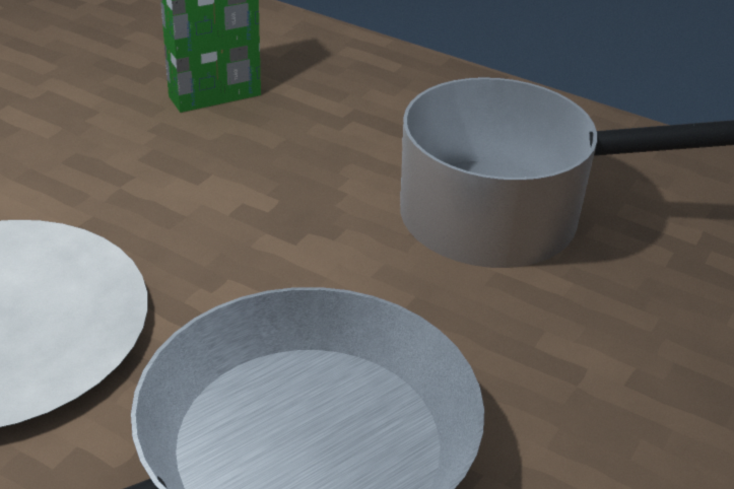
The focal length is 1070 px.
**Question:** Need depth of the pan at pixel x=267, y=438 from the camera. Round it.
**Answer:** Around 76 centimeters

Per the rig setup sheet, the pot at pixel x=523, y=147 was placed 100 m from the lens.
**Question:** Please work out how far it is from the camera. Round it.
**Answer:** It looks closer to 103 centimeters, so I'd double-check that 100 m.

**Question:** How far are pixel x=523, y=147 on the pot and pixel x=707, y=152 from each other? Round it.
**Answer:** Around 21 centimeters

